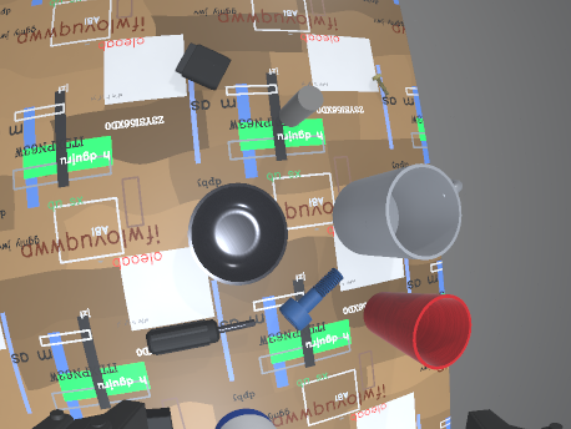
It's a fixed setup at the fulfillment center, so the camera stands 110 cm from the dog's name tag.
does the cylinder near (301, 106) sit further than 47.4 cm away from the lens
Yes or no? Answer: no
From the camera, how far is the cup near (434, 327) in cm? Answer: 36.7 cm
